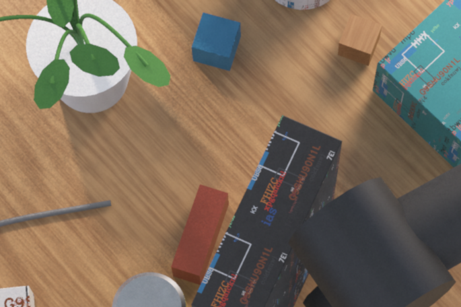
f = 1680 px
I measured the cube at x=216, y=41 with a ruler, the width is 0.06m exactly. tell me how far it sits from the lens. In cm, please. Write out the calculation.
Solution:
True size ~ 6.0 cm (given)
Edge pixels: (195, 35), (236, 47)
Apparent size = sqrt((236 - 195)**2 + (47 - 35)**2) = 43 px
Distance = focal length * true size / apparent size = 1680 * 6.0 / 43 = 234.4 cm
